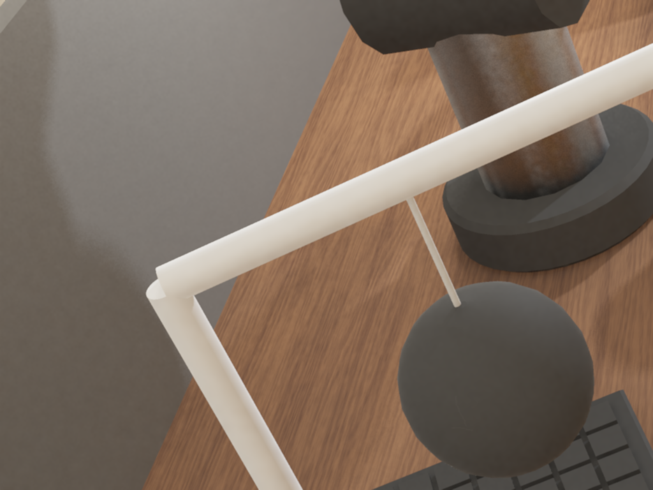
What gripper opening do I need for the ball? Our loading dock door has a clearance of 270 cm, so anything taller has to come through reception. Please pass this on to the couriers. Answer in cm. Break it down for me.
Depth ≈ 43.2 cm
Opposite edges: (397, 379), (594, 379)
Size in the image = 594 - 397 = 197 px
Focal length ≈ 1520 px
Physical size = depth * size in the image / focal length = 43.2 * 197 / 1520 = 5.6 cm
